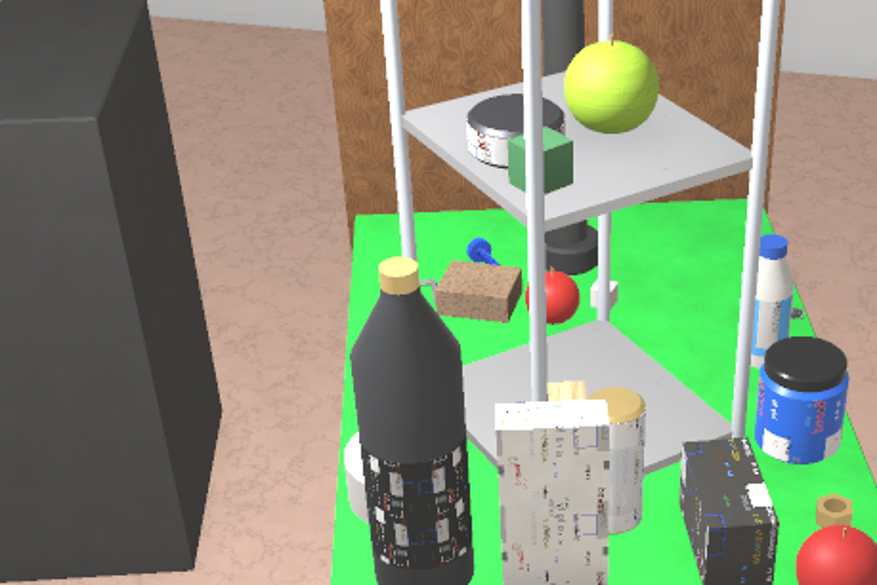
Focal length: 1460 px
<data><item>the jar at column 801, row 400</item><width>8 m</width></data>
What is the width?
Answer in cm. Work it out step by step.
8 m can't be right, so I'll go by the picture.
Depth ≈ 139.4 cm
Edges: (757, 396), (845, 404)
Size in pixels = √((845 - 757)² + (404 - 396)²) = 88 px
Real size = depth × size in pixels / focal length = 139.4 × 88 / 1460 = 8.4 cm
